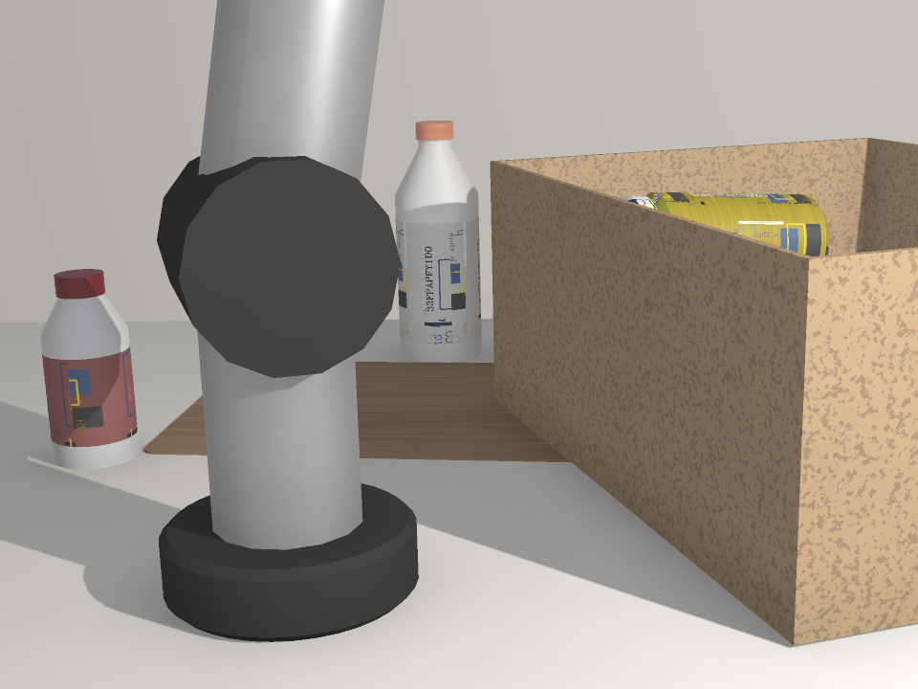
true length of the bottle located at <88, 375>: 12 centimetres
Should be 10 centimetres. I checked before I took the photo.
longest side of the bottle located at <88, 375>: 10 centimetres
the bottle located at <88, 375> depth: 65 centimetres
